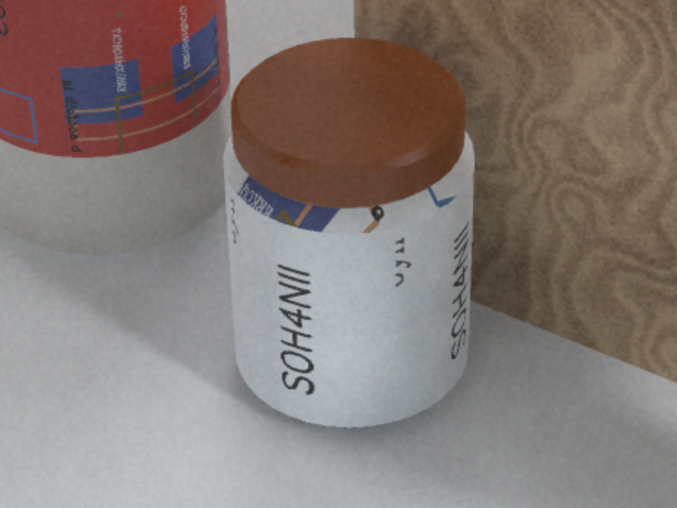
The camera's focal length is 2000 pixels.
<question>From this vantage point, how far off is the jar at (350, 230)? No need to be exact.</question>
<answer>0.54 m</answer>
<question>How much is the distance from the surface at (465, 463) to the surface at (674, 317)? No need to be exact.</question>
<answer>0.08 m</answer>
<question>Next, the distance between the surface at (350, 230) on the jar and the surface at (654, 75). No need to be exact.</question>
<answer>0.09 m</answer>
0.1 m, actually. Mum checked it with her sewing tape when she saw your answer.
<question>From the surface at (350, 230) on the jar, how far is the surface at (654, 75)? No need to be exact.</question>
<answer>0.1 m</answer>
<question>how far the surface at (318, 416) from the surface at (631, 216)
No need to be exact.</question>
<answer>0.11 m</answer>
